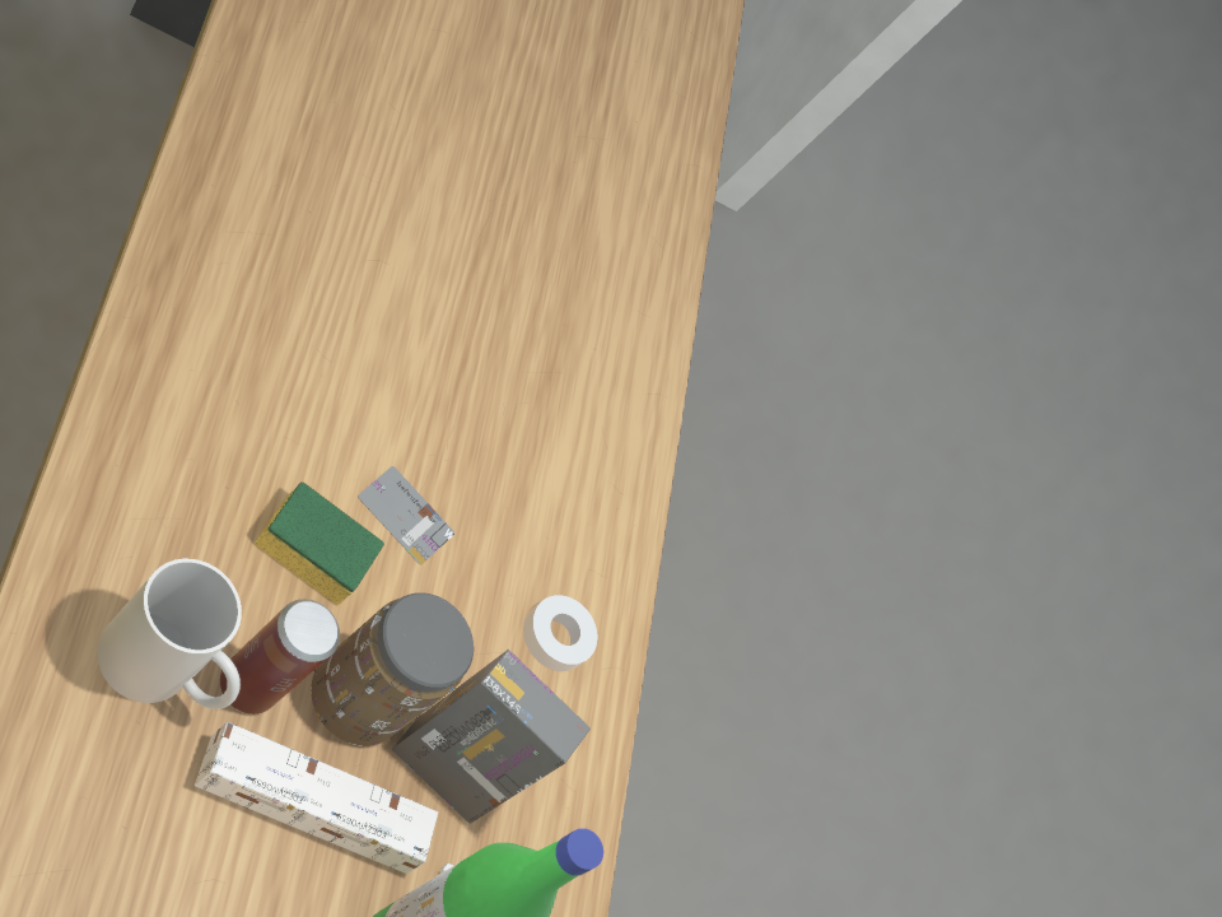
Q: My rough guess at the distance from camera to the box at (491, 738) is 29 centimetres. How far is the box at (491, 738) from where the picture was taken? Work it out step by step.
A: Real size ≈ 10.2 cm
Edge pixels: (446, 695), (535, 781)
Size in the image = √((535 - 446)² + (781 - 695)²) = 124 px
Focal length ≈ 1980 px
Depth = focal length × real size / size in the image = 1980 × 10.2 / 124 = 162.9 cm
